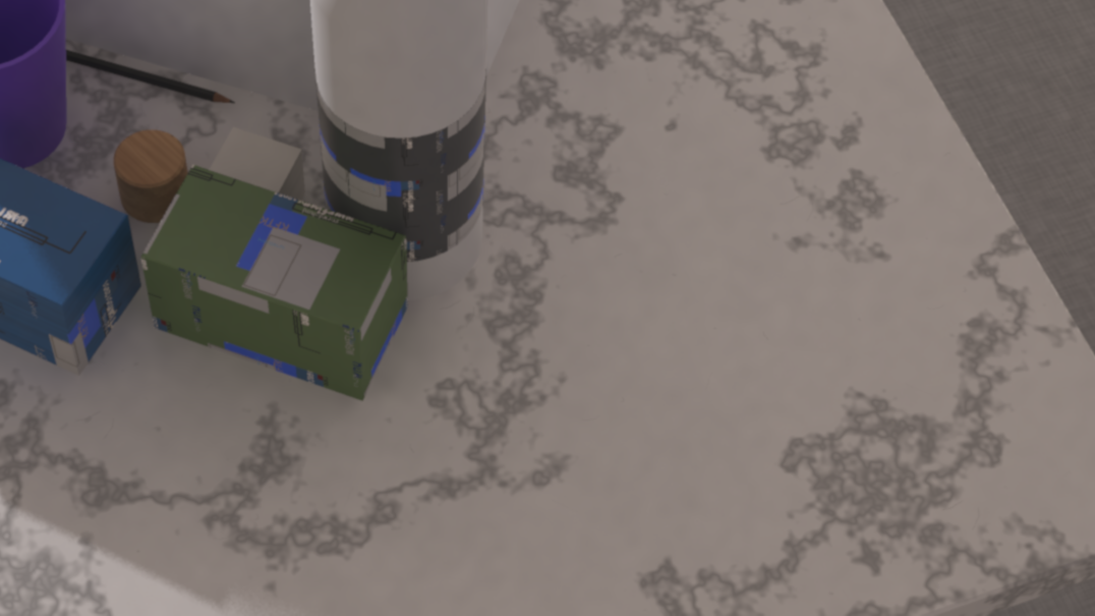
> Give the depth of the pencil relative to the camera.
About 141cm.
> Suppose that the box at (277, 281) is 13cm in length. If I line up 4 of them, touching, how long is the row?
52cm.
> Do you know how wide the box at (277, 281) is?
About 8.7cm.
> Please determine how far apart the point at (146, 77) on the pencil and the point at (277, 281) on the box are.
About 19.8cm.
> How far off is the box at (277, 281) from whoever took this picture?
About 114.5cm.
